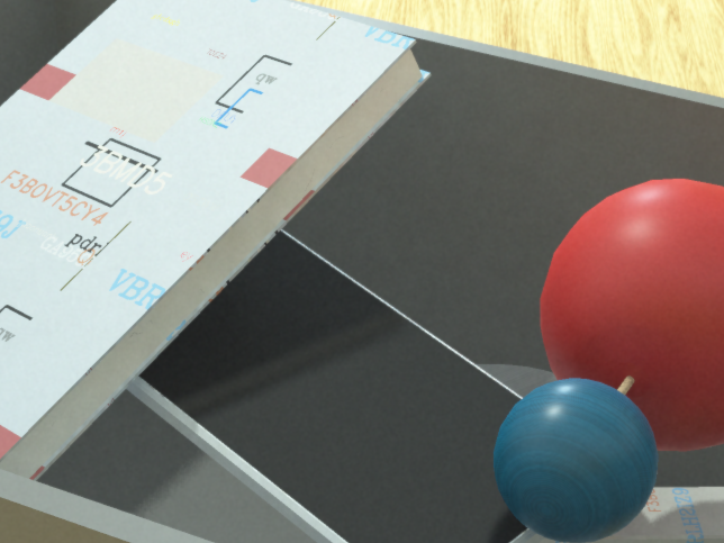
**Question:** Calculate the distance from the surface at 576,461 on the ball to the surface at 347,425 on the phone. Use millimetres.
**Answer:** Somewhere around 82 mm.

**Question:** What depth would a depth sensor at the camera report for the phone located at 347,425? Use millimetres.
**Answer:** I'd say 522 mm.

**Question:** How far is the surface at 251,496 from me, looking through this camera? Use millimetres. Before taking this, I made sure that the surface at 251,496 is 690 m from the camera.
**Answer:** About 693 mm, going by the photo. Is 690 m a typo?

